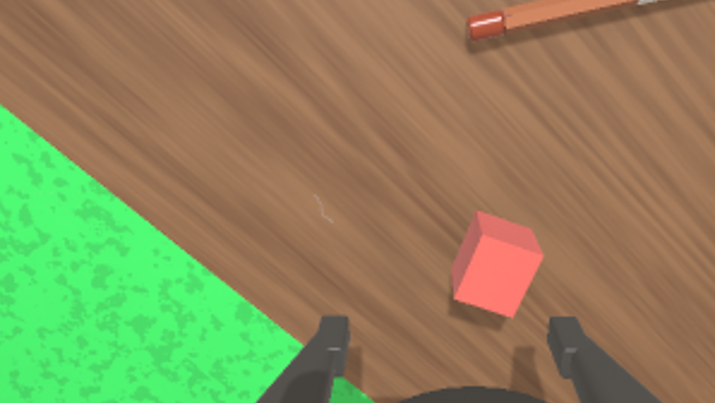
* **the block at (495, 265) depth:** 19.4cm
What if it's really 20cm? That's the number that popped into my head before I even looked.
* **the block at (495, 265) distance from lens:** 19.4cm
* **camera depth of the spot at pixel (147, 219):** 23cm
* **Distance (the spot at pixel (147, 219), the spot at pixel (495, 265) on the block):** 13.4cm
